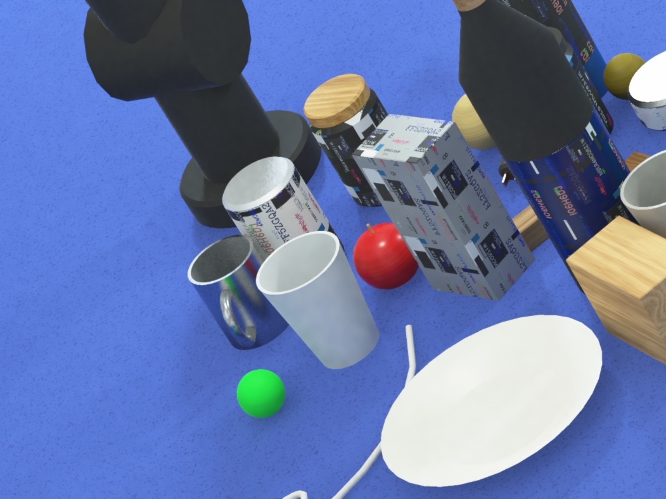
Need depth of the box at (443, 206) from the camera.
~10.5 feet
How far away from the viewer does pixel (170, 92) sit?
~11.5 feet
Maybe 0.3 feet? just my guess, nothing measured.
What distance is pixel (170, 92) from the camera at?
~11.5 feet
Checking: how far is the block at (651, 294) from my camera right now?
~9.8 feet
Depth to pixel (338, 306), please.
~10.7 feet
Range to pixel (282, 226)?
~11.1 feet
